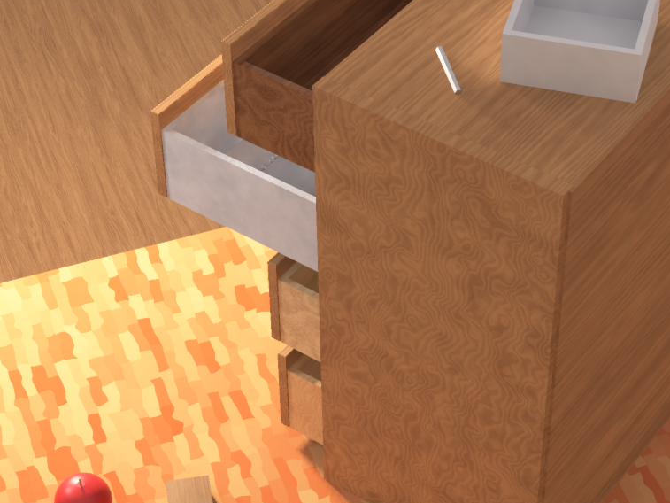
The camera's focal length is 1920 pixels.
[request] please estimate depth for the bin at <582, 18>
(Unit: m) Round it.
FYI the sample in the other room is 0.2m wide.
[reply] 1.9m
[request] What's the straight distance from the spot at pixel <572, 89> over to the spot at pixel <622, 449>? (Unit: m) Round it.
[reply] 0.5m
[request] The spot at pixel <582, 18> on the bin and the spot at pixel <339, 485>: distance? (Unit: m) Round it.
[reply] 0.7m
